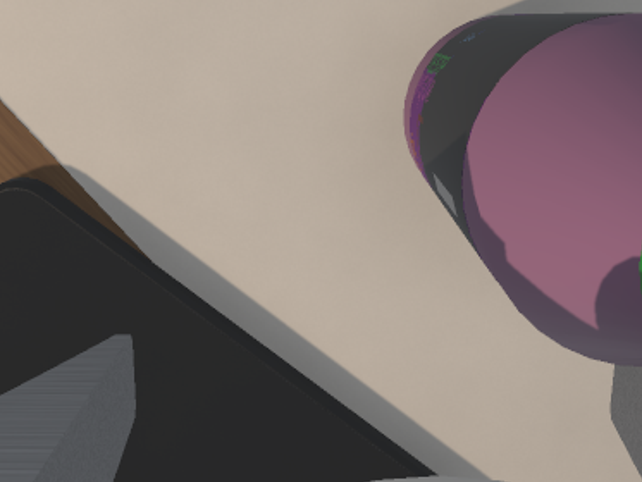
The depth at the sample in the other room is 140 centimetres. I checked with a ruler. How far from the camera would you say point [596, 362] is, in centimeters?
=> Depth: 24 centimetres.
